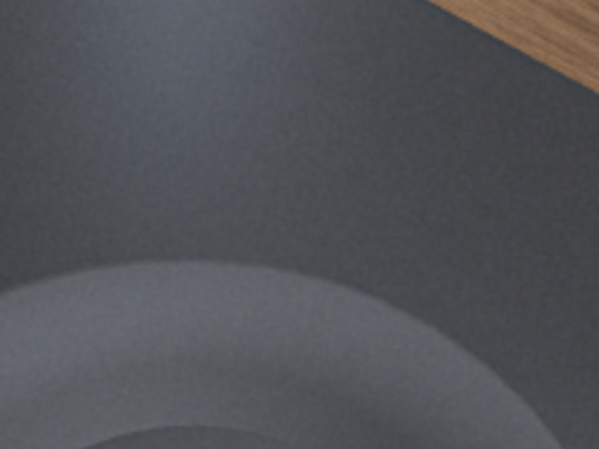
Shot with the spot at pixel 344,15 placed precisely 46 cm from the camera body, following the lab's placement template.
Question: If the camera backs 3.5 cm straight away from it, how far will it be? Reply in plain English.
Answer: Going by the figure you gave, it's 49.5 cm.

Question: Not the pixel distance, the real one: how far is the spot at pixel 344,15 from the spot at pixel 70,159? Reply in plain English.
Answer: In the real scene, the spot at pixel 344,15 and the spot at pixel 70,159 are separated by 16 cm, point to point.

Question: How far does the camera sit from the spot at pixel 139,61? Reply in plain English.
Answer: Along the camera's viewing axis, the spot at pixel 139,61 is 41.6 cm out.

